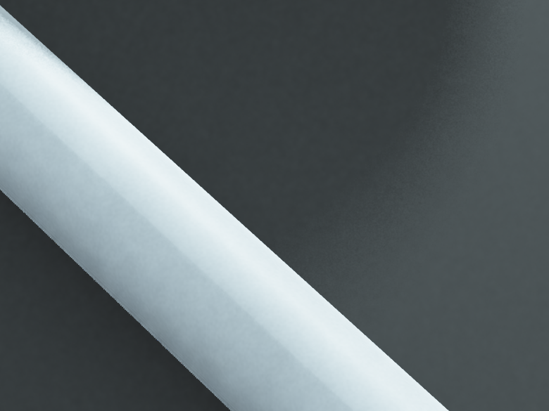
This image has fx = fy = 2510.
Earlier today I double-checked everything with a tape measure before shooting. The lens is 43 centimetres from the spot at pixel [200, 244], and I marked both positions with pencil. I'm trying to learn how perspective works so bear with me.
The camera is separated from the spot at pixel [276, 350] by 42 centimetres.
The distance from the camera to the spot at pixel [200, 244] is 43 centimetres.
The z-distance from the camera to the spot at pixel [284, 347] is 42 centimetres.
